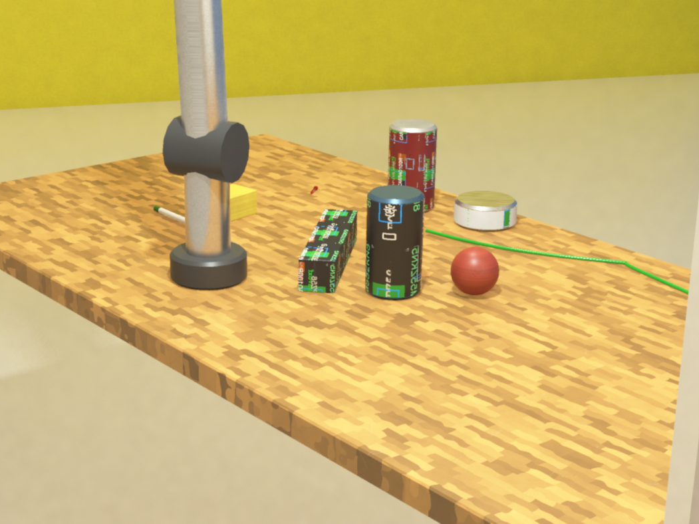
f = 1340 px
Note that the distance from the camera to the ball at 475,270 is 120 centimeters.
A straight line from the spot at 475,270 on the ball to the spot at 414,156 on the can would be 27 centimeters long.
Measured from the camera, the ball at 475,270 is 120 centimeters away.
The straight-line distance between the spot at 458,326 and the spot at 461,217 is 27 centimeters.
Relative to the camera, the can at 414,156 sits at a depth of 143 centimeters.
